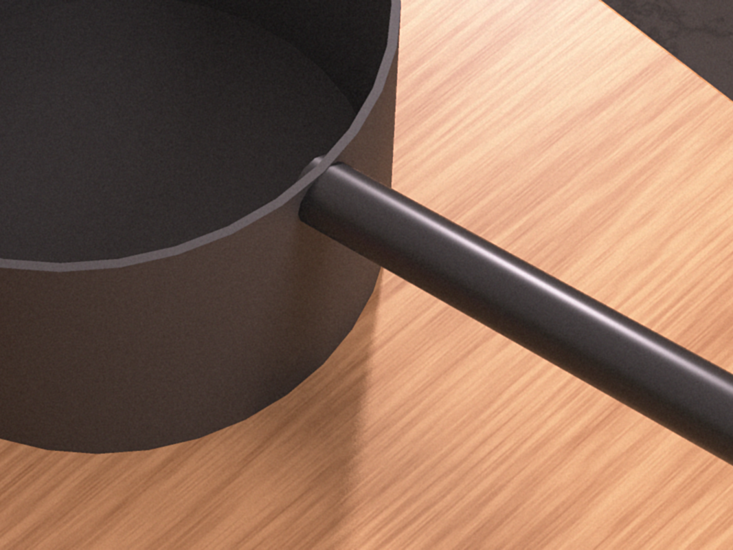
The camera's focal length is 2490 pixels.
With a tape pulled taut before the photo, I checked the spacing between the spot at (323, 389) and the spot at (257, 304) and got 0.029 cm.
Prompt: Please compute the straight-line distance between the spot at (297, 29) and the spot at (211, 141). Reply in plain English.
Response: approx 5 cm

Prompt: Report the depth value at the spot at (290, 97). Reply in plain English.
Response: I'd say 90 cm.

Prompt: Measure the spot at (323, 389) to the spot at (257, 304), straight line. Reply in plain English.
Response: That 0.029 cm doesn't fit this picture. I'd estimate 7 cm.

